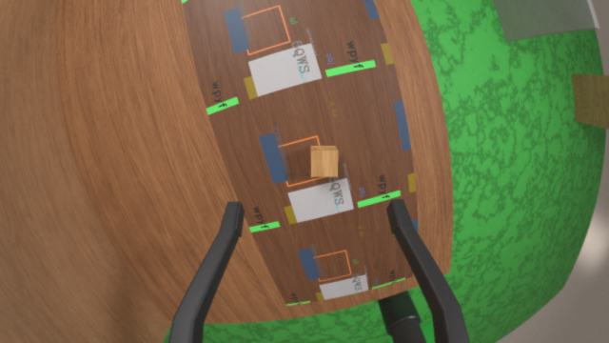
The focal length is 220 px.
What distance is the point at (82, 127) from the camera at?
roughly 30 cm

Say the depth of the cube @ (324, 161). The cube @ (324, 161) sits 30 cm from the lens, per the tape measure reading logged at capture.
30 cm

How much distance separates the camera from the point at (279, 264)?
roughly 39.7 cm

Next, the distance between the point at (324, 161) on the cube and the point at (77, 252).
roughly 58.6 cm

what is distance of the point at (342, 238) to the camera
roughly 37.7 cm

